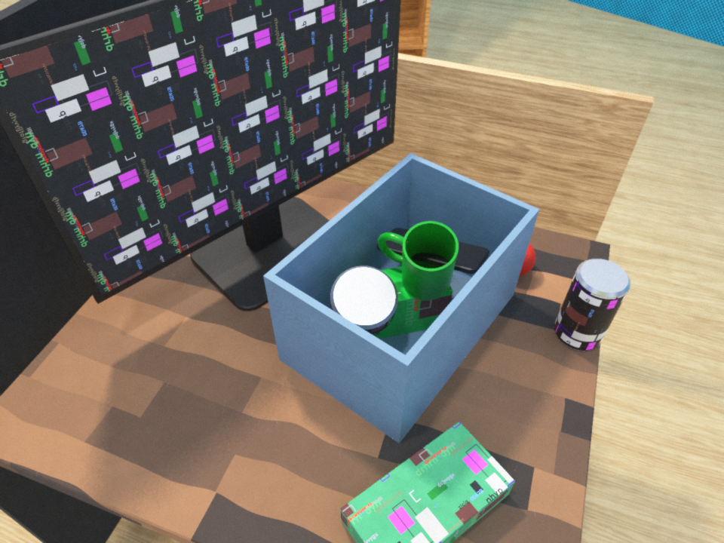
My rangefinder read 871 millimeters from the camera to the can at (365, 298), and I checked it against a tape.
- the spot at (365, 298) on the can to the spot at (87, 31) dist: 506 millimeters
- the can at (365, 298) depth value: 871 millimeters
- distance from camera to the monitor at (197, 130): 852 millimeters
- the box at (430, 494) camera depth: 757 millimeters
